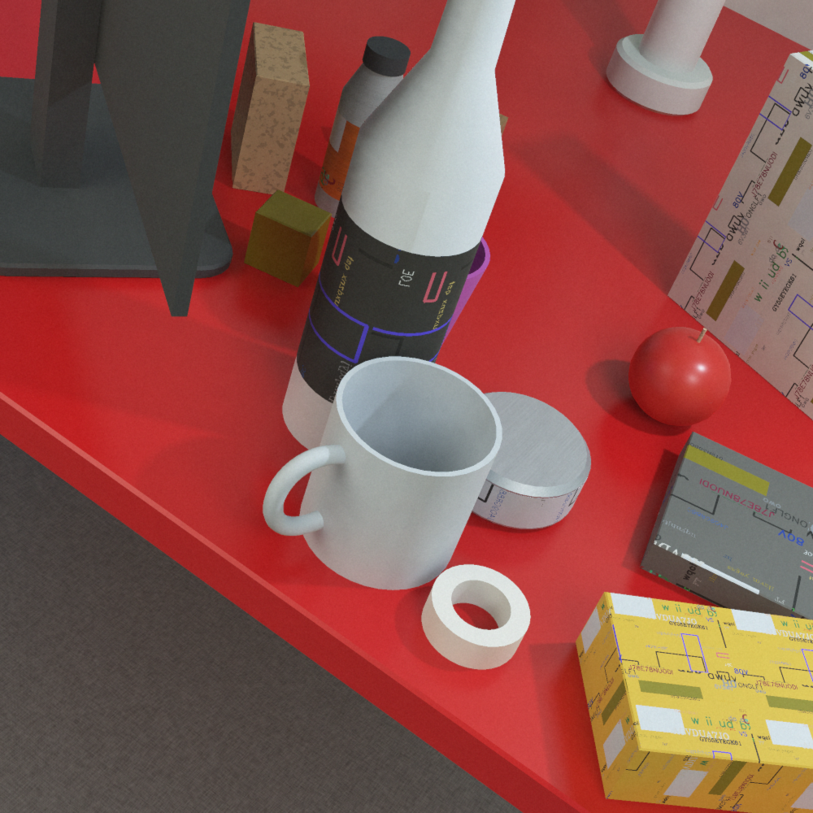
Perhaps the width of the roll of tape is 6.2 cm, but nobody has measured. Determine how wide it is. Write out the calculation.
Depth ≈ 64.2 cm
Edges: (429, 594), (521, 640)
Apparent size = √((521 - 429)² + (640 - 594)²) = 103 px
Focal length ≈ 1270 px
Actual size = depth × apparent size / focal length = 64.2 × 103 / 1270 = 5.2 cm
